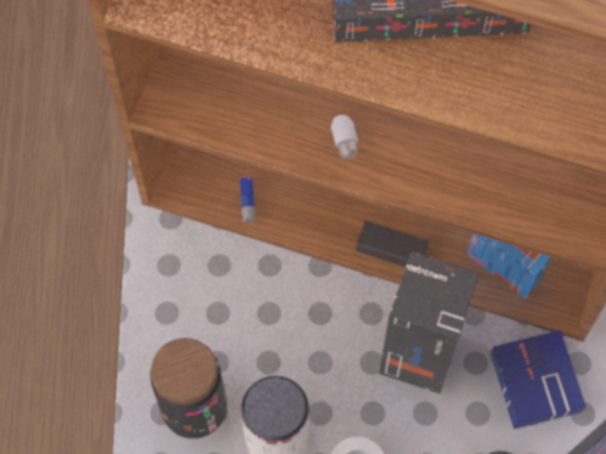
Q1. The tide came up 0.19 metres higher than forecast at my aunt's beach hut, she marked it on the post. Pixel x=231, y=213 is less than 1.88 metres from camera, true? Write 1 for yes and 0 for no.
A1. 1

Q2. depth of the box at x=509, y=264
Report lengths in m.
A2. 1.51

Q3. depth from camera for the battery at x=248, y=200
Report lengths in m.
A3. 1.58

